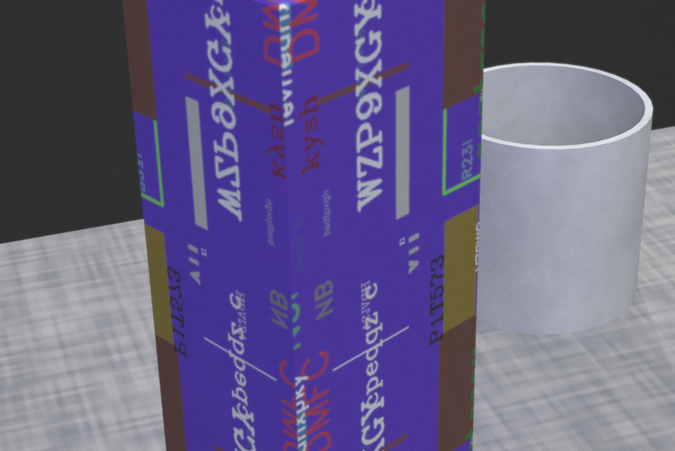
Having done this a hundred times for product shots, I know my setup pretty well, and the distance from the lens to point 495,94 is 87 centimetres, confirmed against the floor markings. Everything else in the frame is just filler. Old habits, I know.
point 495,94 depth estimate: 87 centimetres.
